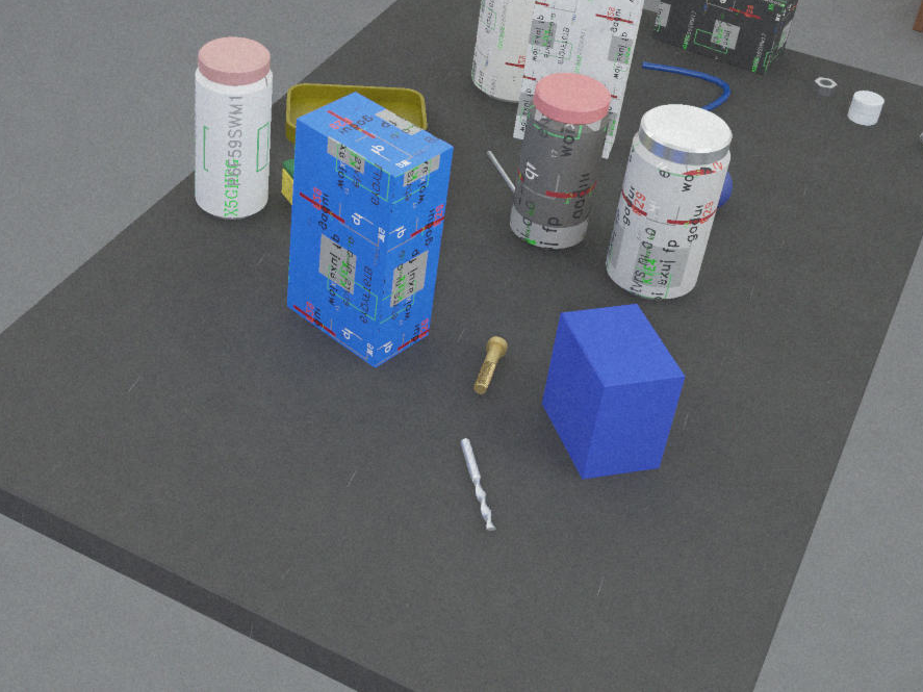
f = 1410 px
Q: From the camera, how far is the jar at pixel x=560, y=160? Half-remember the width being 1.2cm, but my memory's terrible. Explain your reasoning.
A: True span: about 6.3 cm
Edge pixels: (521, 153), (599, 169)
Span in the image = sqrt((599 - 521)^2 + (169 - 153)^2) = 80 px
Distance = focal length * true span / span in the image = 1410 * 6.3 / 80 = 111.0 cm
